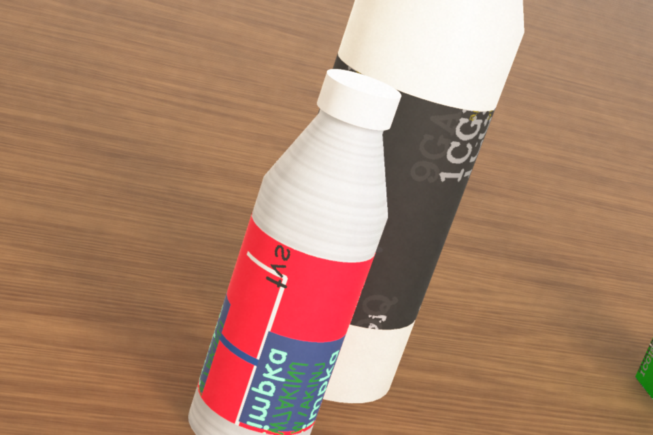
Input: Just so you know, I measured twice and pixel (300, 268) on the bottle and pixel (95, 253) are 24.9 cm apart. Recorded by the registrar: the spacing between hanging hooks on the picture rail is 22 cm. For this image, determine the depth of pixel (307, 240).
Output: 55.3 cm.
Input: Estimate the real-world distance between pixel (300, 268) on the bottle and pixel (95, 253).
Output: 24.9 cm.
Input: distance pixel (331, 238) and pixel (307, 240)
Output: 1.1 cm.
